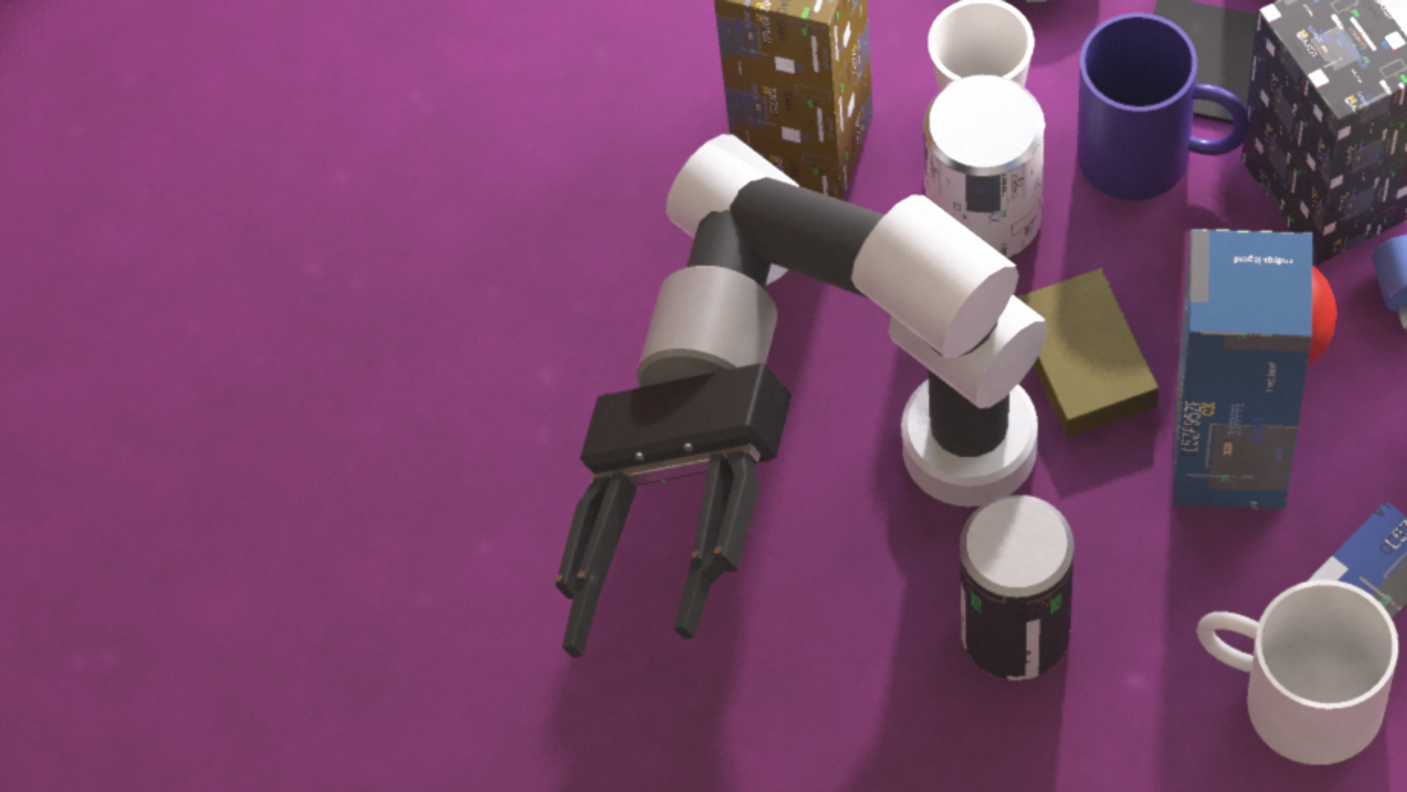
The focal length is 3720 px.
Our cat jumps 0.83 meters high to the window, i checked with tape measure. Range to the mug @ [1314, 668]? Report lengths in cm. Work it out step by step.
Real size ≈ 9.8 cm
Opposite edges: (1248, 705), (1389, 617)
Size in the image = √((1389 - 1248)² + (705 - 617)²) = 166 px
Distance = focal length × real size / size in the image = 3720 × 9.8 / 166 = 219.6 cm
